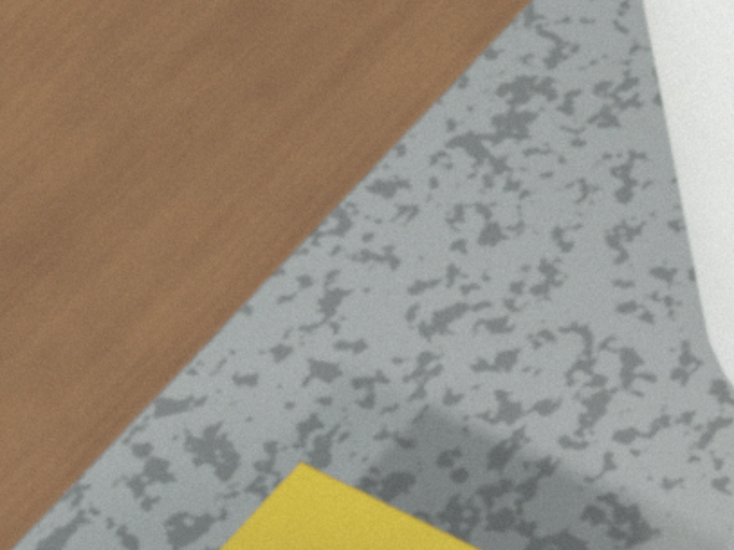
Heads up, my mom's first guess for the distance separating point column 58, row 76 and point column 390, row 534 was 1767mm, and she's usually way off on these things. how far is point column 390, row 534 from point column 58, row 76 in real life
1369mm
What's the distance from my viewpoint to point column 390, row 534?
419mm
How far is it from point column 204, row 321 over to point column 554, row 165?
1148mm
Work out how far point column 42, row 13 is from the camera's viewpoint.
1810mm
